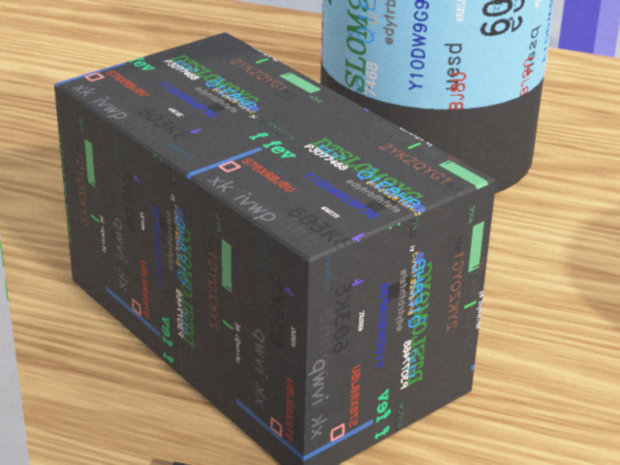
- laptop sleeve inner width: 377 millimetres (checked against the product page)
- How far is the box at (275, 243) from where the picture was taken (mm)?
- 325 millimetres
